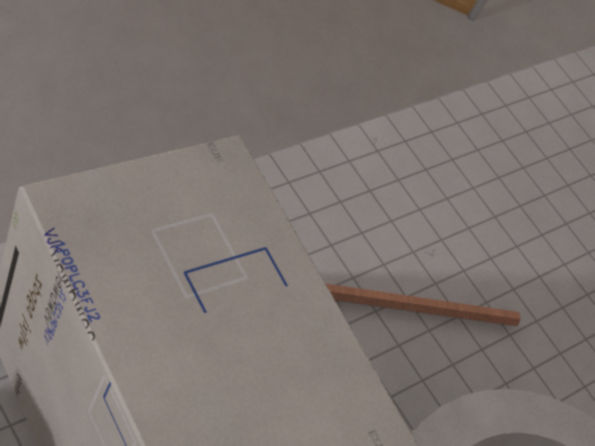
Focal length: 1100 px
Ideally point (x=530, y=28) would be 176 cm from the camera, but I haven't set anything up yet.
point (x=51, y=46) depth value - 156 cm.
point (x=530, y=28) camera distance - 194 cm.
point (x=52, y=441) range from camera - 32 cm.
